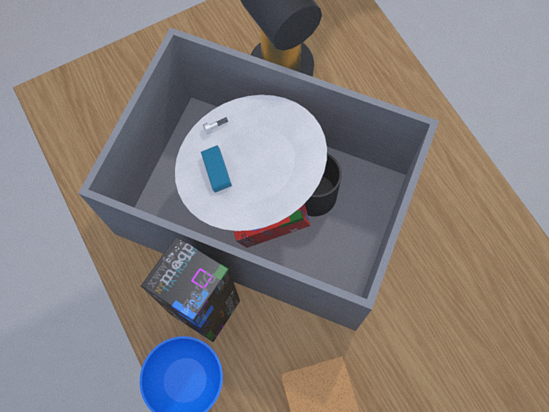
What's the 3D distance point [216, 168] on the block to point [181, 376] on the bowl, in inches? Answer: 11 in
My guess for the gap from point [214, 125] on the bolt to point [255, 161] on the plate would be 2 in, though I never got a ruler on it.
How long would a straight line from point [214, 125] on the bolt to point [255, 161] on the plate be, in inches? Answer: 3 in
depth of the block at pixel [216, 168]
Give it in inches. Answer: 31 in
